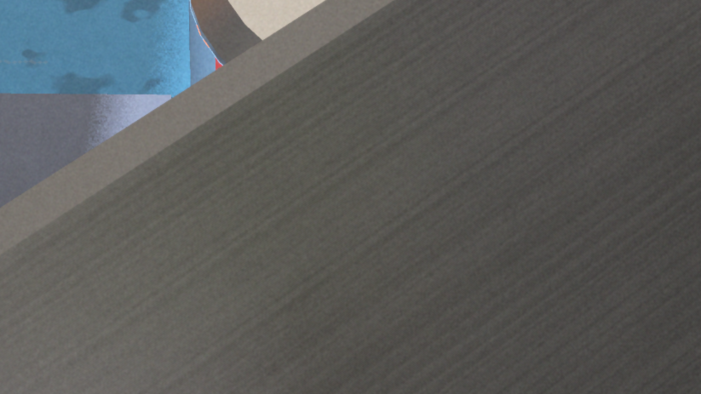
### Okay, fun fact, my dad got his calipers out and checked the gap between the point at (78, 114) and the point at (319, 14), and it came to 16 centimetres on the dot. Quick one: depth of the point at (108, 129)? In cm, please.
65

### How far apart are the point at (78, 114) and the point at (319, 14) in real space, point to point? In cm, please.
16

